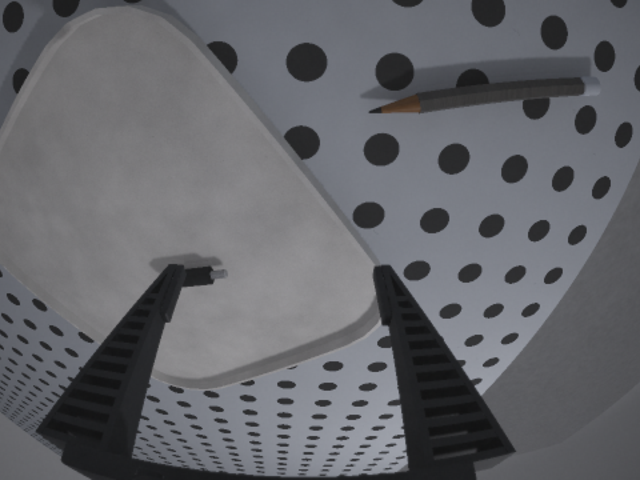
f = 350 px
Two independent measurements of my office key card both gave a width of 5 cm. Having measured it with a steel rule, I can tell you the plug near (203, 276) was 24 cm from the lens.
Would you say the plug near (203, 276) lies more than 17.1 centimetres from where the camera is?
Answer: Yes.
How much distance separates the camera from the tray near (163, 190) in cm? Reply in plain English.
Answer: 20.8 centimetres.
